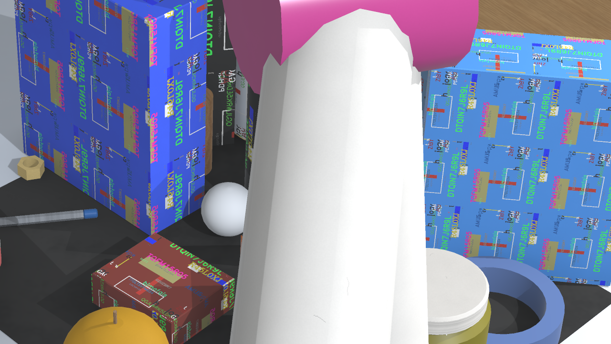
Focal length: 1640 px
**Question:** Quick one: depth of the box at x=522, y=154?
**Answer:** 1205 mm

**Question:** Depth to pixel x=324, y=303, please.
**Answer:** 726 mm

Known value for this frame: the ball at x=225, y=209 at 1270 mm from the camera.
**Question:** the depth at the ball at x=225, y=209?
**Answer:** 1270 mm

